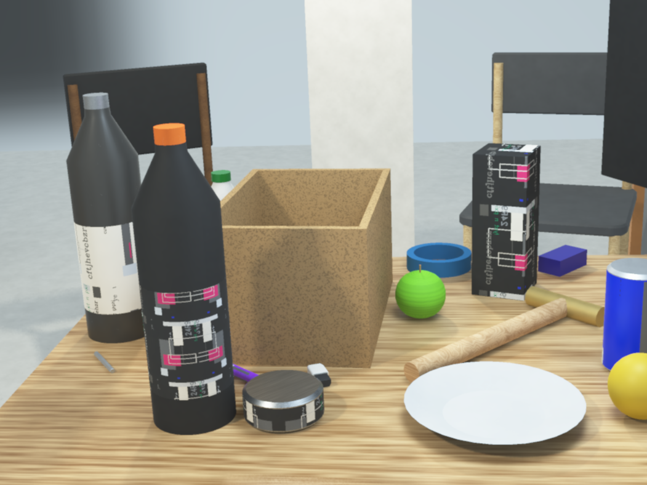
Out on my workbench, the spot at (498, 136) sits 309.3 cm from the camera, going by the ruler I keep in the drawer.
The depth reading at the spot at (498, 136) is 309.3 cm.
